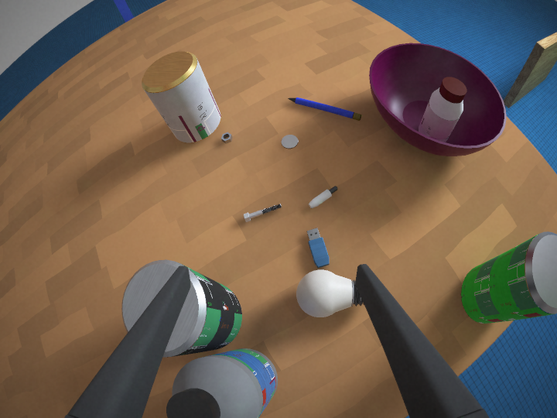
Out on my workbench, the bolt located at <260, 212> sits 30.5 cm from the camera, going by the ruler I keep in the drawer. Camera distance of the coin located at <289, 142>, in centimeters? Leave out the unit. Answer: 34.3
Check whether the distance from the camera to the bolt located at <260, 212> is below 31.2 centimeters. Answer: yes
